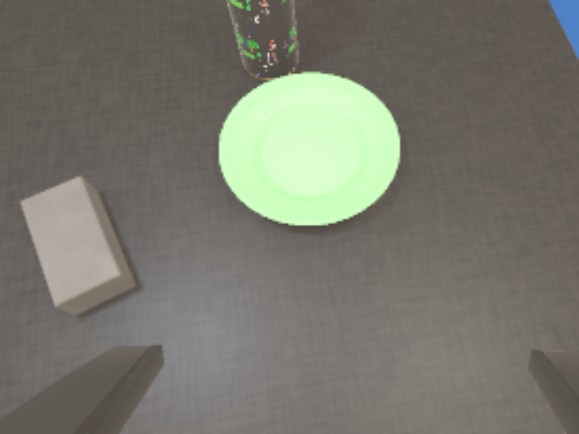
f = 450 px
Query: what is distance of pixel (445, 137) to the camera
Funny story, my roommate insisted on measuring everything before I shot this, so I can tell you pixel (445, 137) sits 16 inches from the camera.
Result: 16 inches
